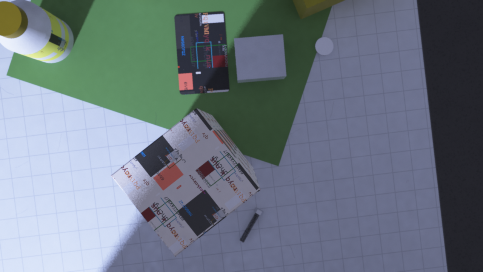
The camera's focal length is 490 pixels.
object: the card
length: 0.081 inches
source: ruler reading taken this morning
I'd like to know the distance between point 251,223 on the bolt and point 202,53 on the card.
7.5 inches

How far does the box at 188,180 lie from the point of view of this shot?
13.3 inches

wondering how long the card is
0.081 inches can't be right. It looks like about 3.4 inches.

